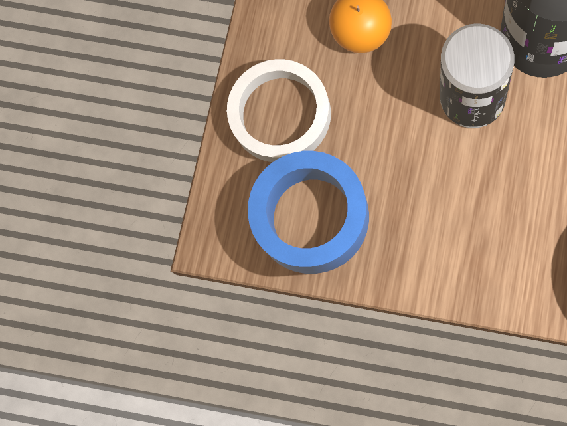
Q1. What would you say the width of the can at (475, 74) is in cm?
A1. 6.3 centimetres, roughly.

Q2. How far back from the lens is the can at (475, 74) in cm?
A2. Somewhere near 94.4 centimetres.

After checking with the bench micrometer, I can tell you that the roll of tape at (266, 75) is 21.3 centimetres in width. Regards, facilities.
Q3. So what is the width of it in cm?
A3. You said it's 21.3 centimetres.

